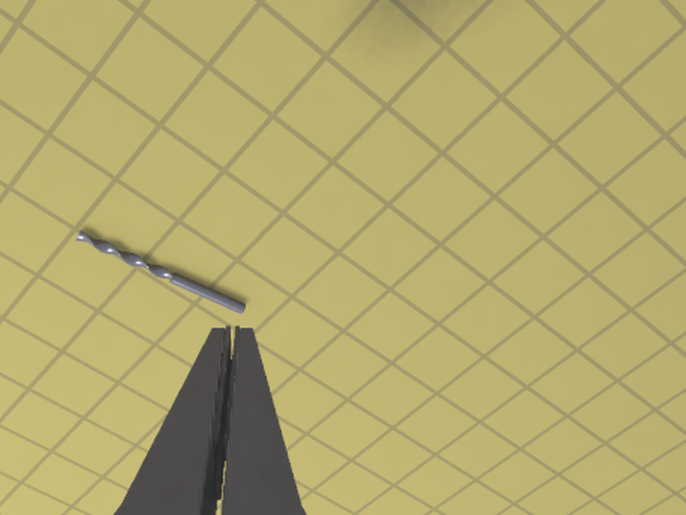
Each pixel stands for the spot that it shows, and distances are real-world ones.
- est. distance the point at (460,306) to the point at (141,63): 0.13 metres
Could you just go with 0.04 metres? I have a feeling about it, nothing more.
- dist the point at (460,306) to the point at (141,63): 0.13 metres
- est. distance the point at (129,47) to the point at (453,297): 0.13 metres
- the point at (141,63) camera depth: 0.2 metres
